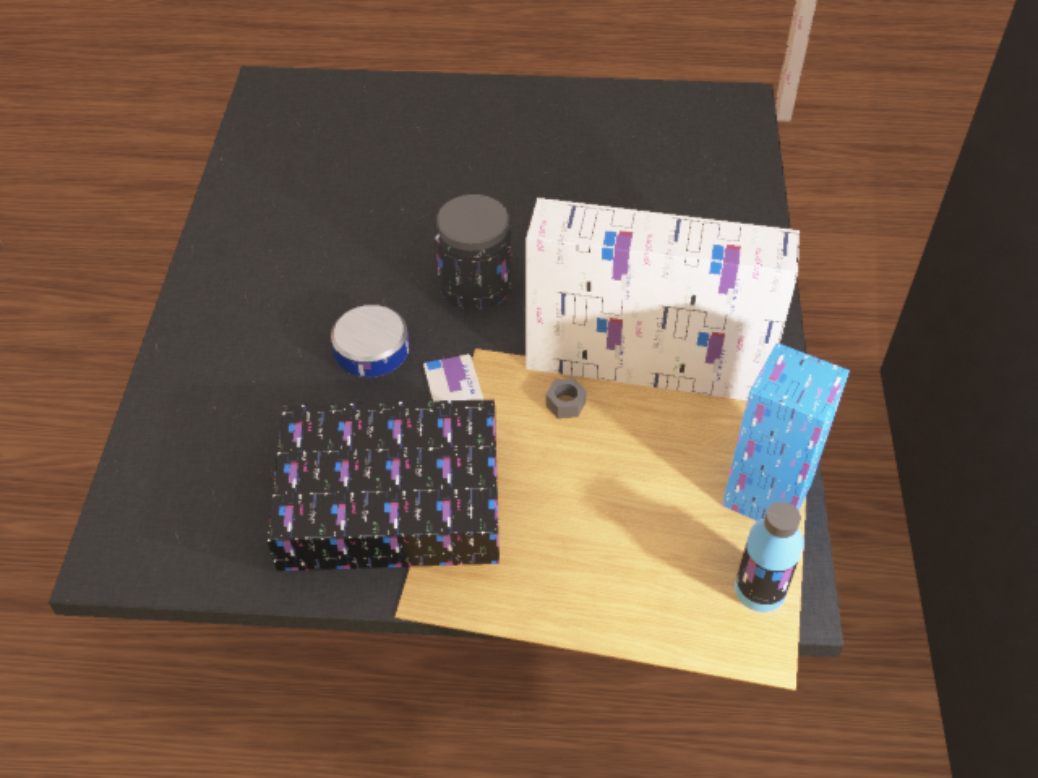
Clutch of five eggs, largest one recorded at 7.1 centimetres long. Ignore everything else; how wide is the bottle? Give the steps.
Distance ≈ 103.5 cm
Opposite edges: (744, 547), (796, 565)
Size in the image = sqrt((796 - 744)^2 + (565 - 547)^2) = 55 px
Focal length ≈ 1150 px
Actual size = distance * size in the image / focal length = 103.5 * 55 / 1150 = 5.0 cm
